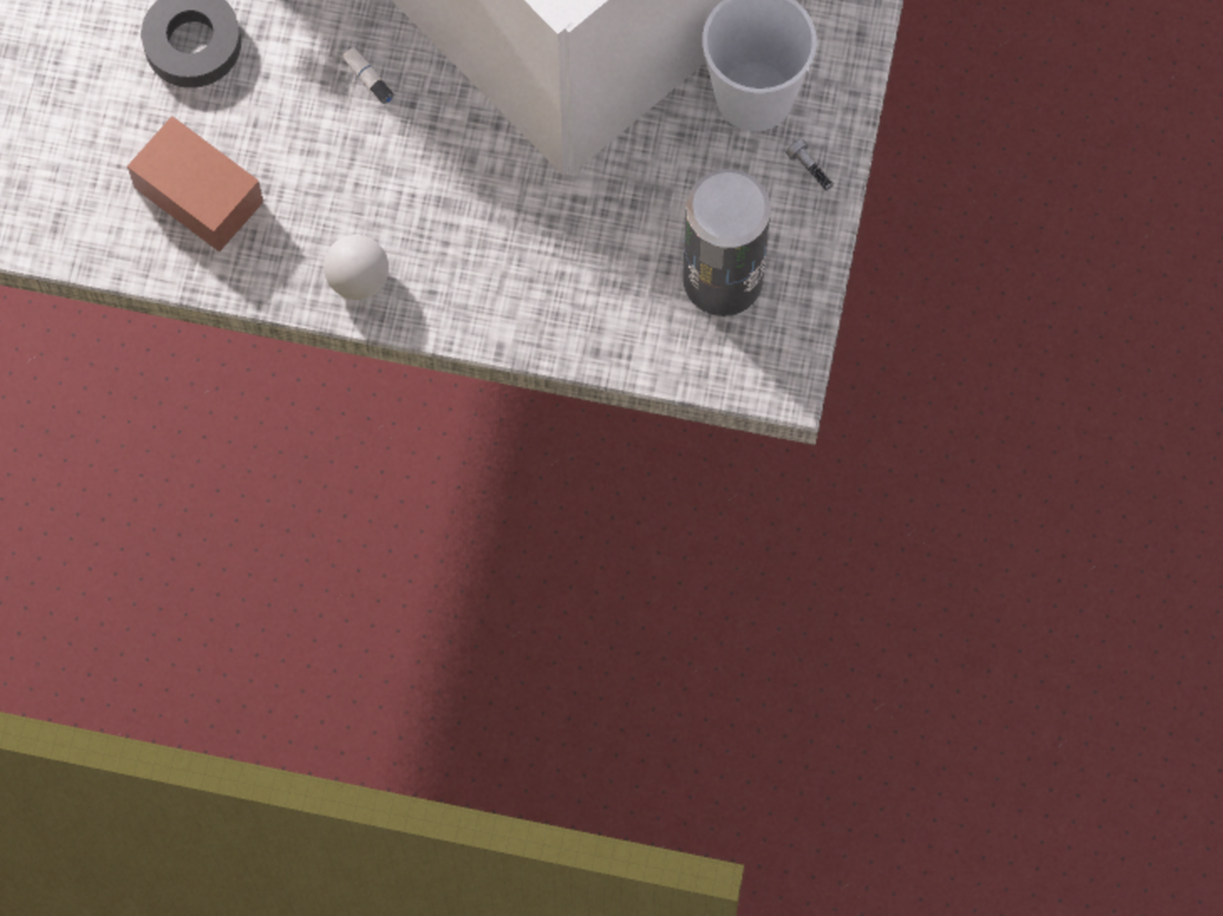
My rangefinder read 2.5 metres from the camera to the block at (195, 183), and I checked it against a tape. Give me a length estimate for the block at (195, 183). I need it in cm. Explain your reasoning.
Depth = 250.0 cm (from the question)
Opposite edges: (146, 146), (245, 220)
Apparent size = √((245 − 146)² + (220 − 146)²) = 124 px
Focal length ≈ 3710 px
Physical size = depth × apparent size ÷ focal length = 250.0 × 124 ÷ 3710 = 8.4 cm
